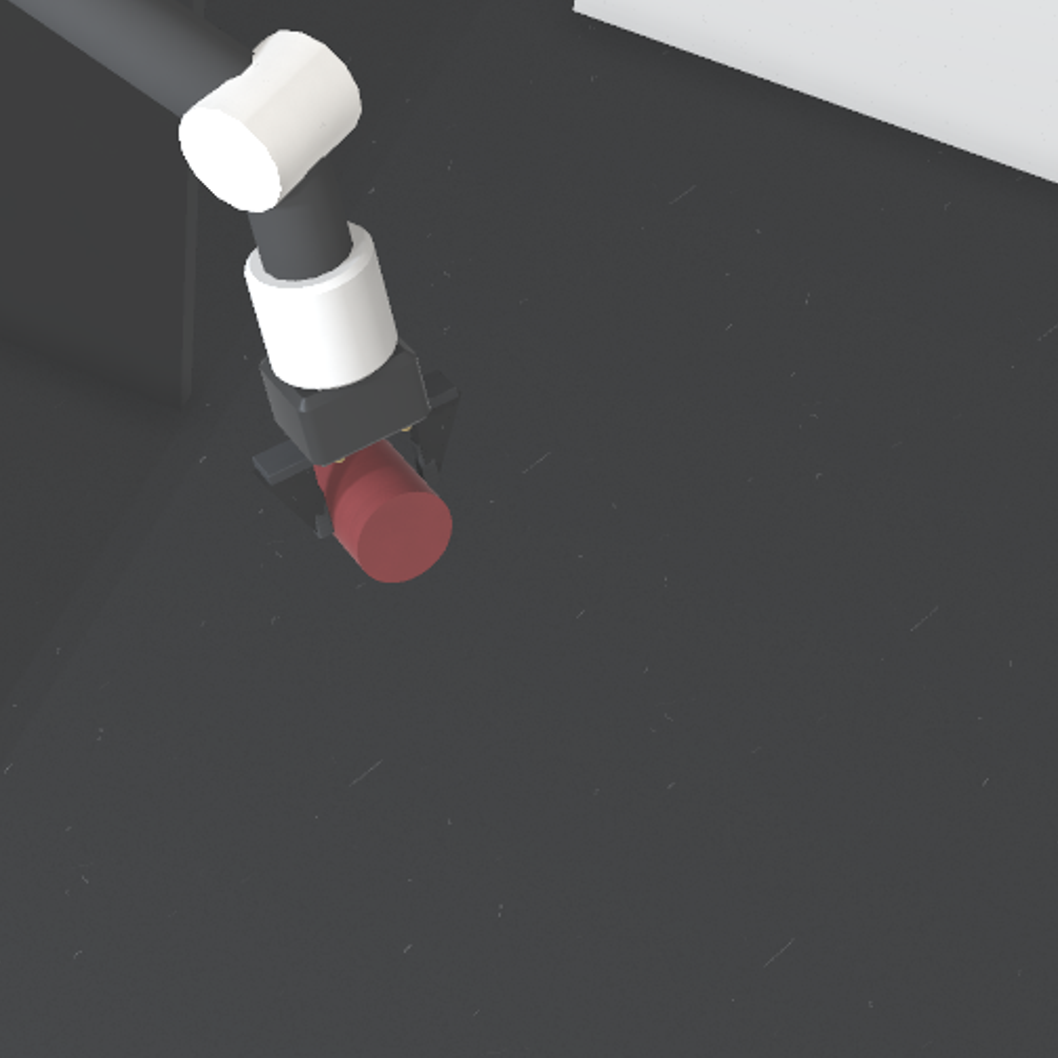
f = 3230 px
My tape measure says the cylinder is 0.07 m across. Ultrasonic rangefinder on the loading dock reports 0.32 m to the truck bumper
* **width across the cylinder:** 0.07 m.
